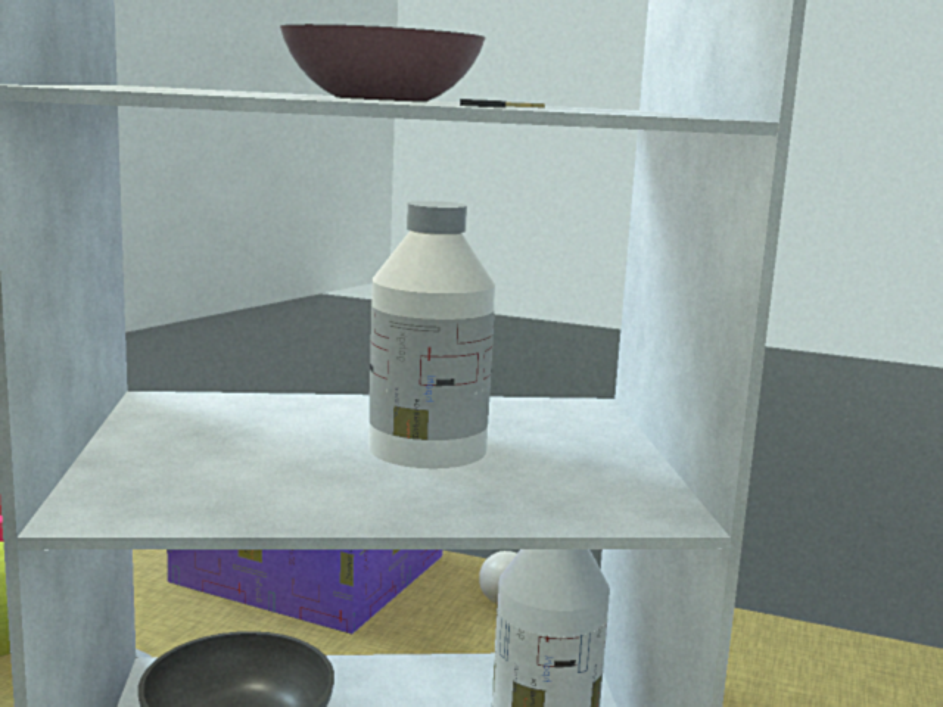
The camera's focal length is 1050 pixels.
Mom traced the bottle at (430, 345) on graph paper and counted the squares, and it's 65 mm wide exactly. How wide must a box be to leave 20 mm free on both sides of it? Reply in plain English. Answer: That would be 105 mm.
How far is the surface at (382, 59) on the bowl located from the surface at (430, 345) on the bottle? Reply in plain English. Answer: Straight line: 146 mm.
